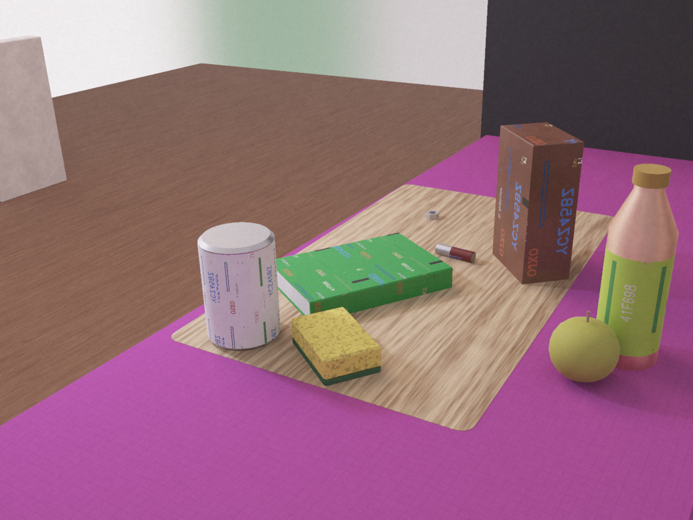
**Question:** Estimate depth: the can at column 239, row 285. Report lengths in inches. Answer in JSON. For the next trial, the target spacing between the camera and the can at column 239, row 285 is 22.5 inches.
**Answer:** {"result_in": 27.8}

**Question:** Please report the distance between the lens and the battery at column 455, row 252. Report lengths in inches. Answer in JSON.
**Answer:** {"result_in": 36.2}

